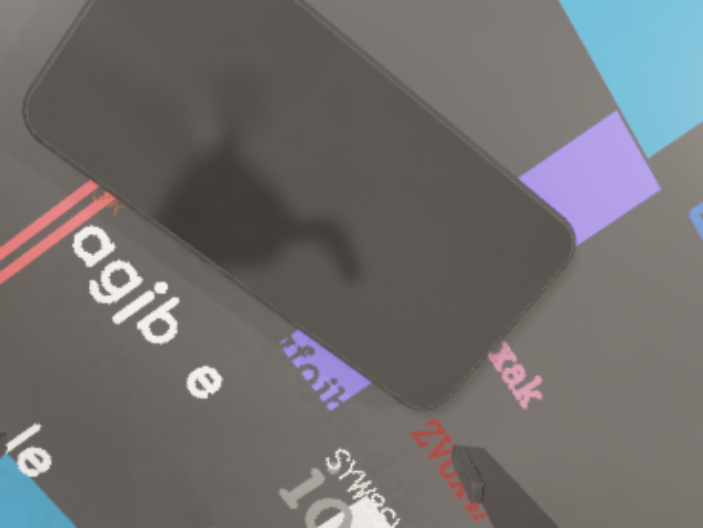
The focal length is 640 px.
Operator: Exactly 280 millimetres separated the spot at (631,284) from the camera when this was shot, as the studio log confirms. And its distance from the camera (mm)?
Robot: 280 millimetres
